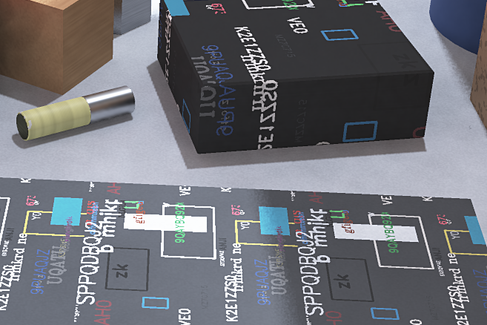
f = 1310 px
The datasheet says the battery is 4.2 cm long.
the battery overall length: 4.2 cm.
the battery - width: 0.9 cm.
